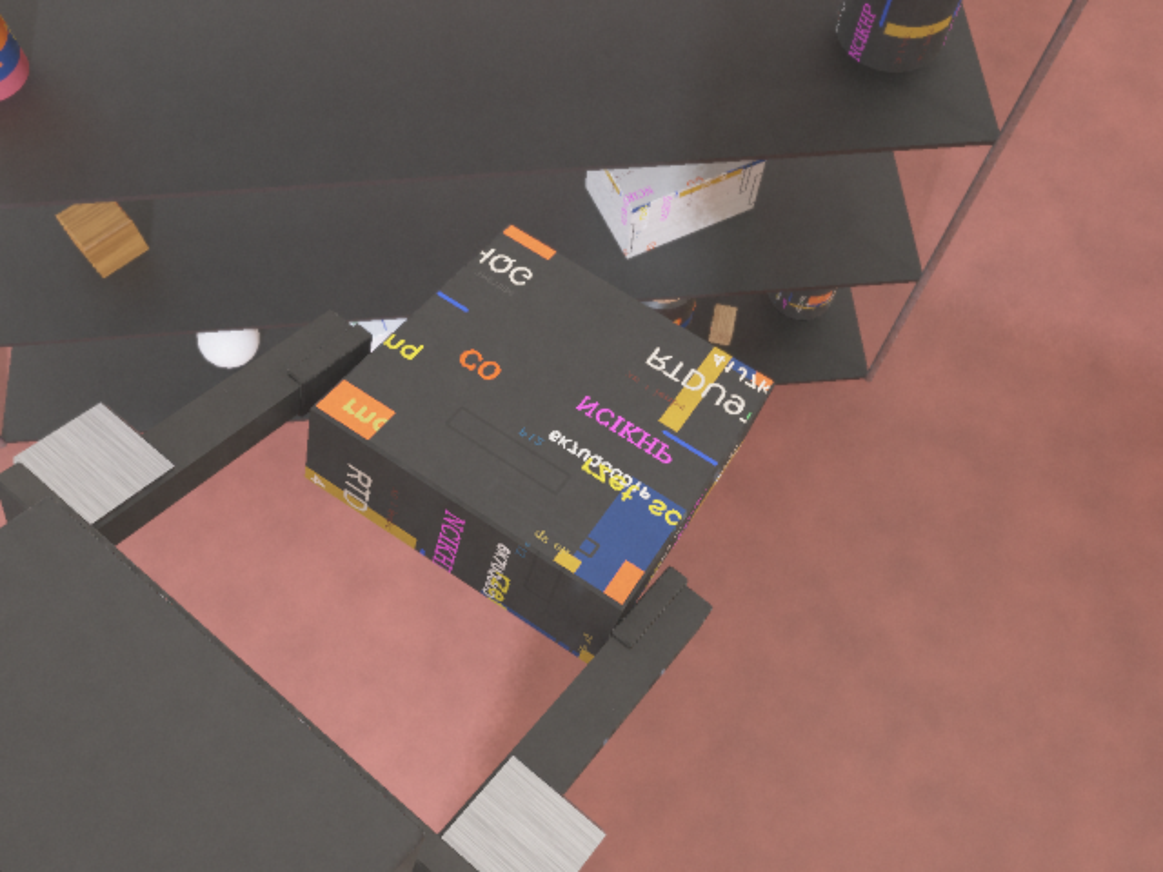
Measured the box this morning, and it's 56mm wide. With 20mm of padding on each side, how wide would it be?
96mm
